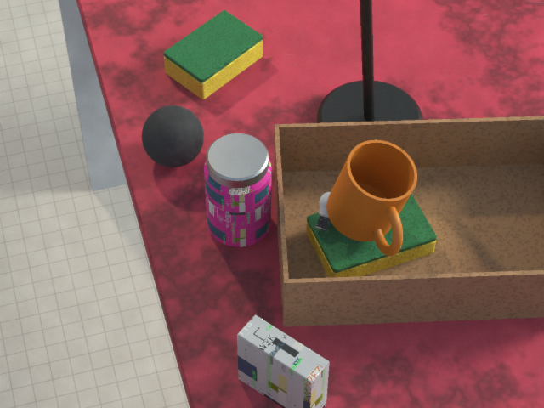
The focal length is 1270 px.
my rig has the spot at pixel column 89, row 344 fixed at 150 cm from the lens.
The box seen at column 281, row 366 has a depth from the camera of 88 cm.
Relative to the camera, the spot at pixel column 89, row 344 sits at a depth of 150 cm.
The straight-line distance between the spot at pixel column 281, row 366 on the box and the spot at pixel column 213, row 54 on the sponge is 34 cm.
